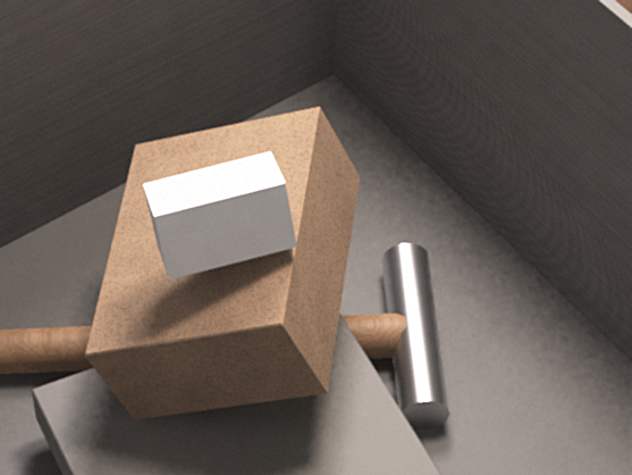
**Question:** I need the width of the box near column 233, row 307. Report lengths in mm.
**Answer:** 122 millimeters

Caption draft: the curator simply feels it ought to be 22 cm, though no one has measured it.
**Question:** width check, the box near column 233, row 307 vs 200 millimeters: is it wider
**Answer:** no

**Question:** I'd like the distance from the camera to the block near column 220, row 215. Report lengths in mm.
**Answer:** 969 millimeters

